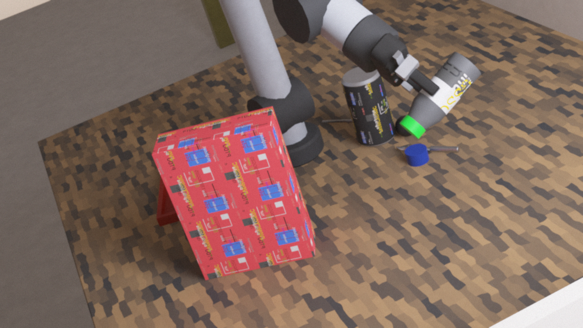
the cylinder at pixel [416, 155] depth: 1.32 meters
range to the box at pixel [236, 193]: 1.15 meters
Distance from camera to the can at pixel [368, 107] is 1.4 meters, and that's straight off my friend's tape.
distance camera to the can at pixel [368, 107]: 1.4 meters
